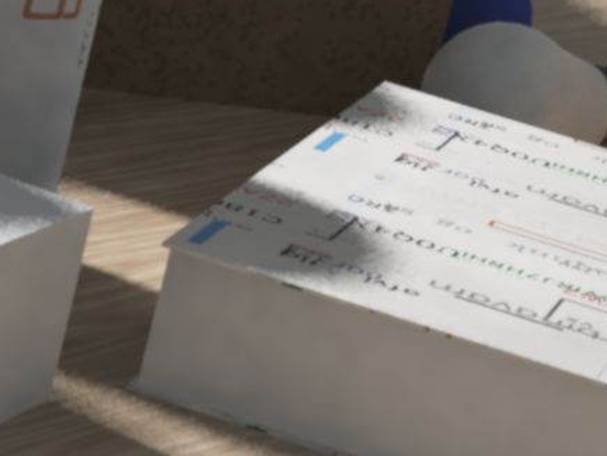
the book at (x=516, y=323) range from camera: 0.755m
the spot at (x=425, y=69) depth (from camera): 1.026m
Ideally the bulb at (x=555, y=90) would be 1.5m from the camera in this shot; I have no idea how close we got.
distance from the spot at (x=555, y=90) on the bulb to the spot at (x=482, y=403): 0.242m
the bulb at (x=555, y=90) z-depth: 0.969m
